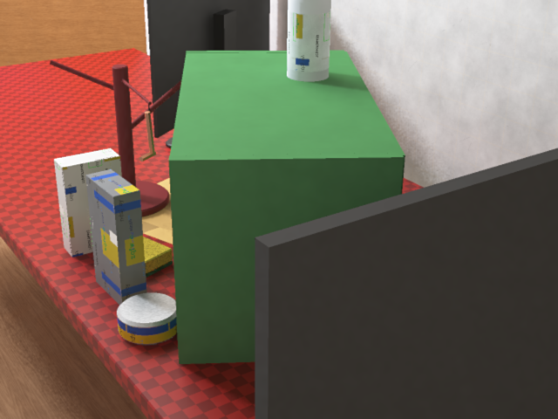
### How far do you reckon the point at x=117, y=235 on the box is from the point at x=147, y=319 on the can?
12.6cm

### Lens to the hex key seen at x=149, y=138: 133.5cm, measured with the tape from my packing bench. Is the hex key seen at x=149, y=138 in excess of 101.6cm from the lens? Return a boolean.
true

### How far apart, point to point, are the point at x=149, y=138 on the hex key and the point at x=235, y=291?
39.3cm

